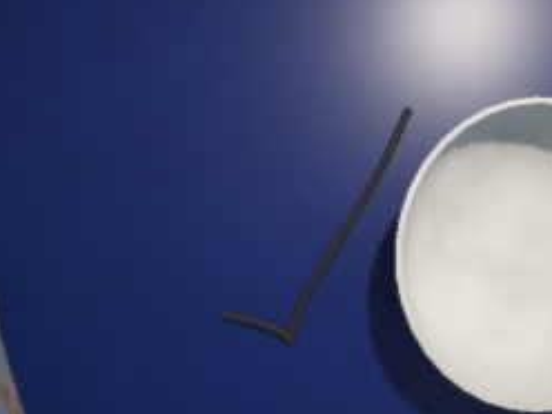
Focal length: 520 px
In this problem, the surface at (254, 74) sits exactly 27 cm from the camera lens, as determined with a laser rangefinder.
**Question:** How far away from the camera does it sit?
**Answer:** 27 cm

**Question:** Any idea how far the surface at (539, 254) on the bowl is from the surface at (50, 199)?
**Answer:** 27.2 cm

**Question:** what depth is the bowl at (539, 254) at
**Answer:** 23.8 cm

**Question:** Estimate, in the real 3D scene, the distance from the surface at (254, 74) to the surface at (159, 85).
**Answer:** 5.4 cm

